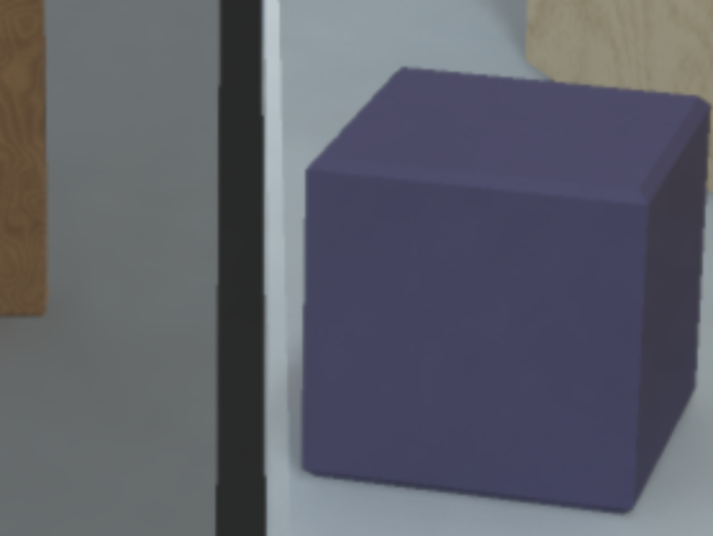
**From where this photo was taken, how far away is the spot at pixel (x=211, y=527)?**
Approximately 257.9cm.

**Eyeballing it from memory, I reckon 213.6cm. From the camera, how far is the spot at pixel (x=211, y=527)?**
The camera is 257.9cm from the spot at pixel (x=211, y=527).

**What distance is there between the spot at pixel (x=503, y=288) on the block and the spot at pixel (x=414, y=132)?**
Just about 2.1cm.

